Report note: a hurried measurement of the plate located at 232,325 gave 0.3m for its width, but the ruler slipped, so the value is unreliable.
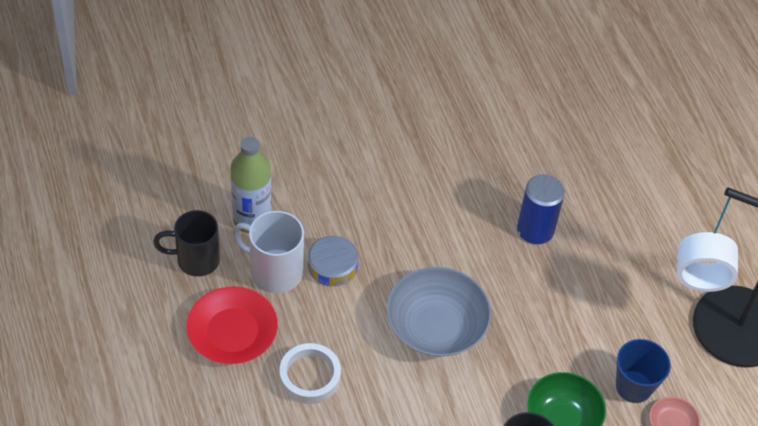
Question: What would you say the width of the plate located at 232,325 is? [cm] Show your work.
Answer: Depth ≈ 236.4 cm
Endpoints: (186, 325), (277, 325)
Size in the image = 277 − 186 = 91 px
Focal length ≈ 1450 px
True size = depth × size in the image ÷ focal length = 236.4 × 91 ÷ 1450 = 14.8 cm
